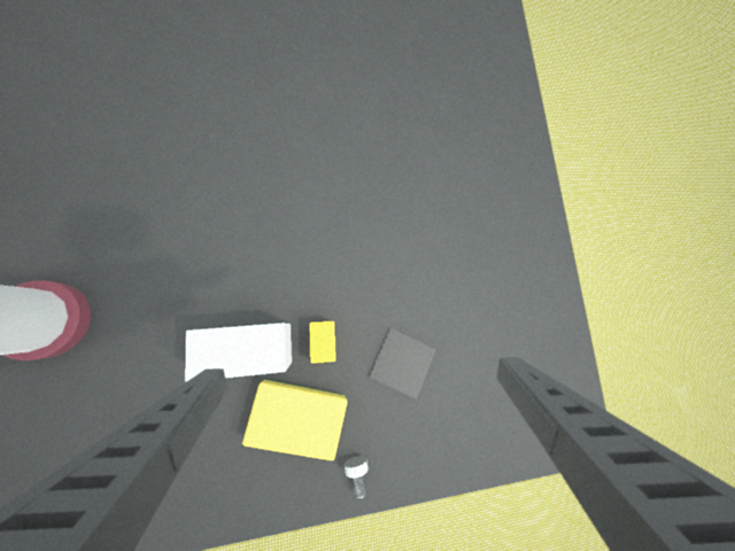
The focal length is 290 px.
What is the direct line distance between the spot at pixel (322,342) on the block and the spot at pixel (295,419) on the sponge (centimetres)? 9.5 cm
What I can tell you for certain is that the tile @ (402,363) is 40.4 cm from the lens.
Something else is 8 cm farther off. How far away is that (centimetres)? 48.4 cm
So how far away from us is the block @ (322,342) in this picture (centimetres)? 36.1 cm
